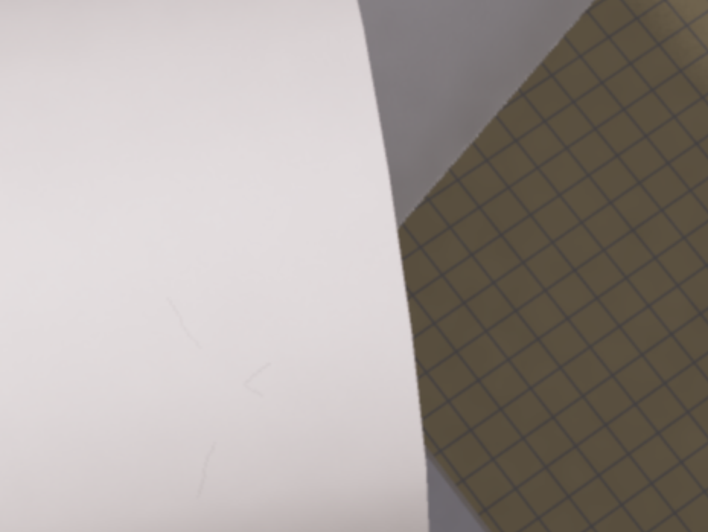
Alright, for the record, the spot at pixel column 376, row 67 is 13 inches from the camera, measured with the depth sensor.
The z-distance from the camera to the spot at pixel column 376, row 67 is 13 inches.
